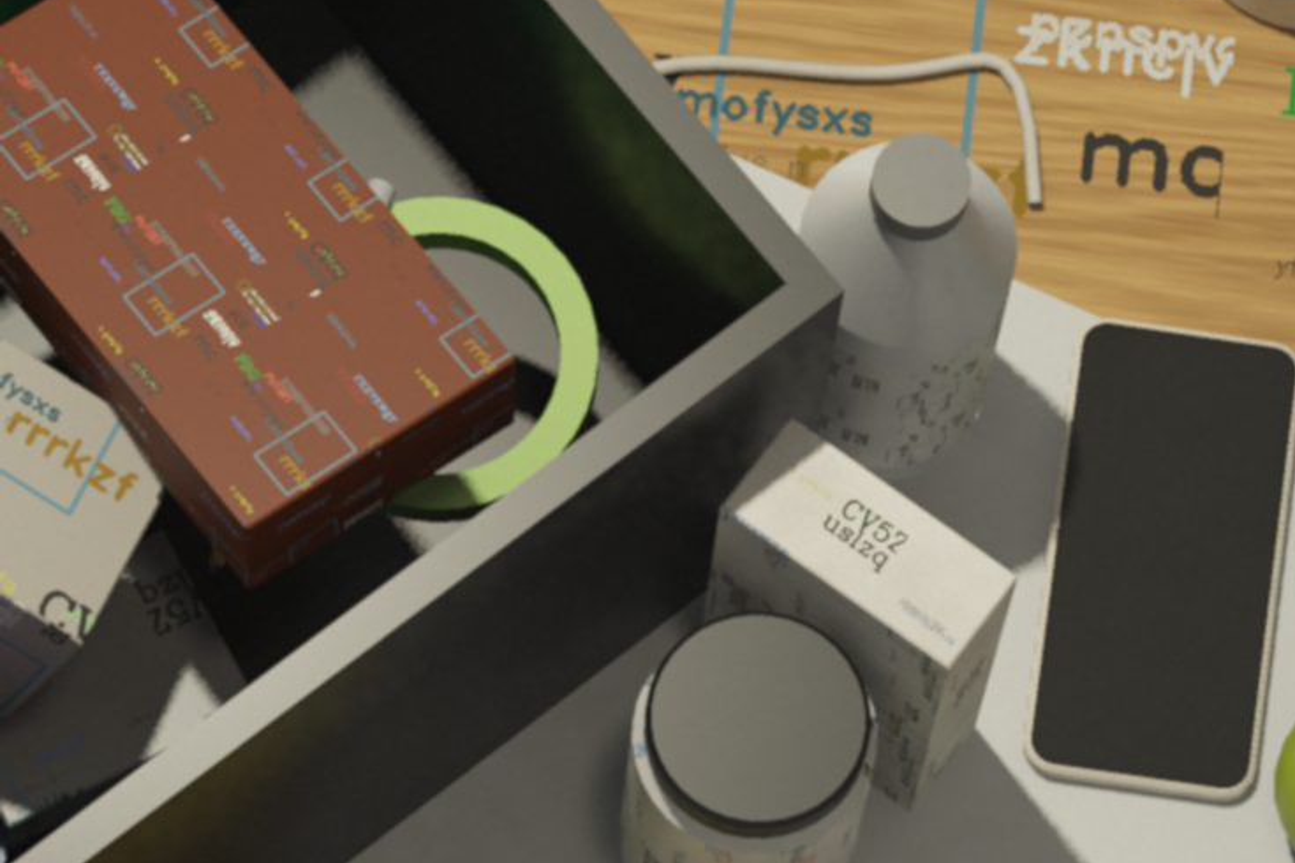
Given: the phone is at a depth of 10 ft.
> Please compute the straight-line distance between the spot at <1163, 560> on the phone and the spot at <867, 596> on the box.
0.8 ft
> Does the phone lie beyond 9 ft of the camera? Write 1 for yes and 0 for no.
1
